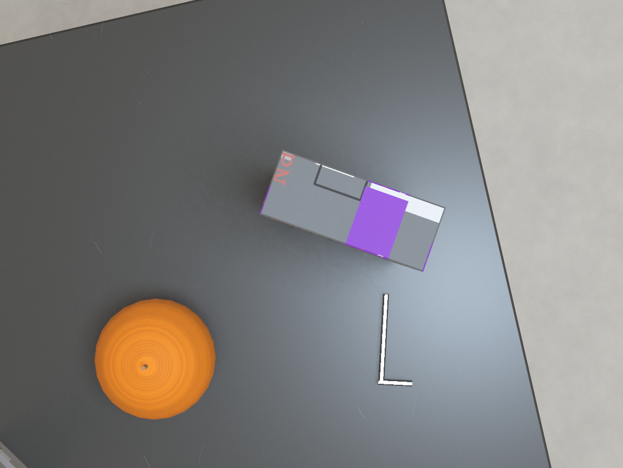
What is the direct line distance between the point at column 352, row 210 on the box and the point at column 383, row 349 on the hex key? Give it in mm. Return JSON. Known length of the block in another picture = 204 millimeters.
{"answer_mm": 189}

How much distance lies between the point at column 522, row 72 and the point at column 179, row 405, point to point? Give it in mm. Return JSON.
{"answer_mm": 926}

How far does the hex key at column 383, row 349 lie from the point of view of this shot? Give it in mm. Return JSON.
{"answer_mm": 669}

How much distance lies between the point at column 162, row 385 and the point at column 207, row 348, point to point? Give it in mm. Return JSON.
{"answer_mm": 39}

